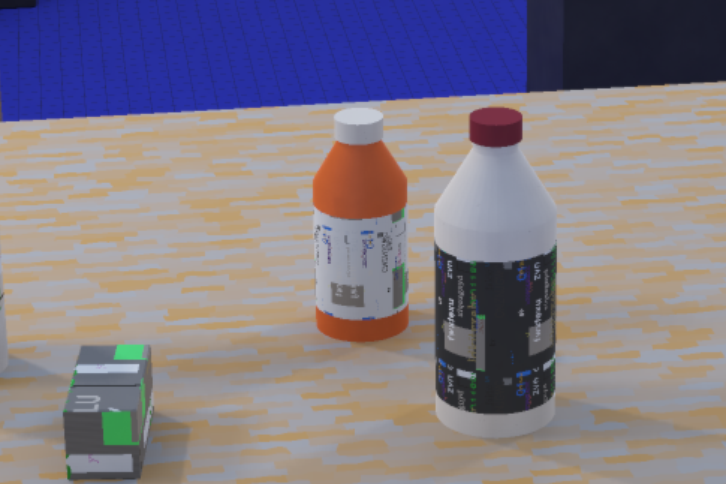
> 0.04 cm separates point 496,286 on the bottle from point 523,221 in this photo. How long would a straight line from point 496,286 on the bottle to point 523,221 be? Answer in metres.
I think there's been a mix-up: it looks like 0.04 m, not 0.04 cm.
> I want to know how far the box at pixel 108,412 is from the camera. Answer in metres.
1.47 m
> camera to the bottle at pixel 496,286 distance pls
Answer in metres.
1.49 m
